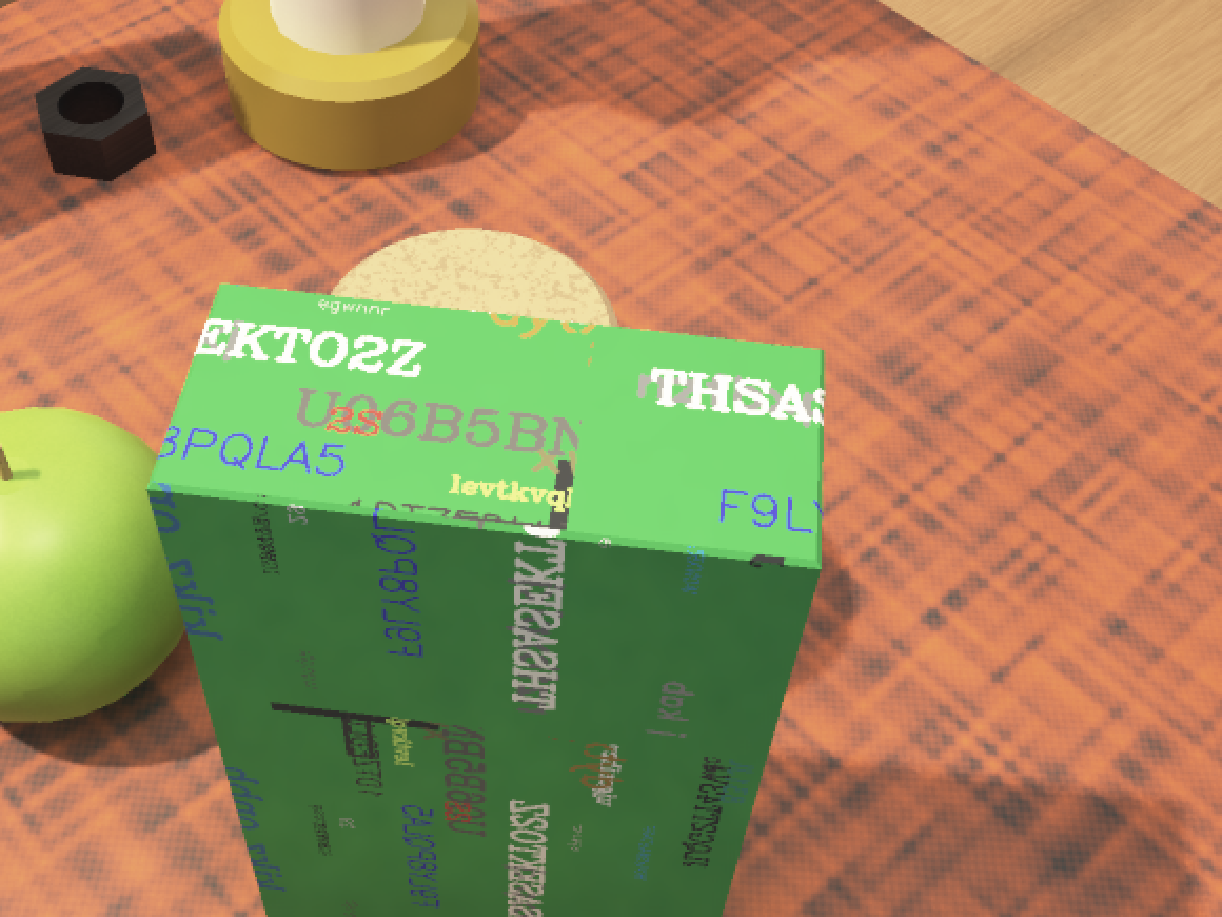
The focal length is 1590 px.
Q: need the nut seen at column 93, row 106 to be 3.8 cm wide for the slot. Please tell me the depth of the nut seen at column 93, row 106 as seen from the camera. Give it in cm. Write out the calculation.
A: True size ≈ 3.1 cm
Edge pixels: (46, 136), (146, 111)
Size in the image = √((146 - 46)² + (136 - 111)²) = 103 px
Depth = focal length · true size / size in the image = 1590 · 3.1 / 103 = 47.9 cm
